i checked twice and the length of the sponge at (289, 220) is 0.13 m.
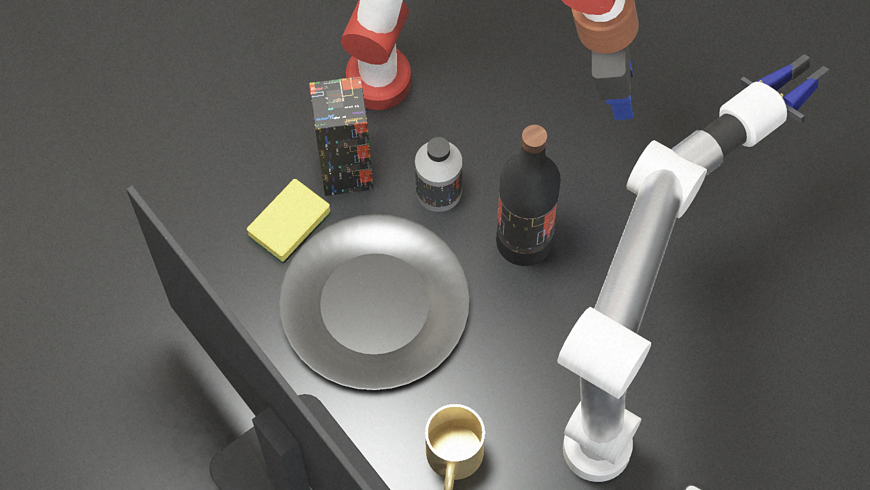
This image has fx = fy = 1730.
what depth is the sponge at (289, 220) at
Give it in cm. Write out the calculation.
Real size ≈ 13.0 cm (your figure)
Edge pixels: (263, 248), (314, 193)
Apparent size = √((314 − 263)² + (248 − 193)²) = 75 px
Depth = focal length × real size / apparent size = 1730 × 13.0 / 75 = 299.9 cm
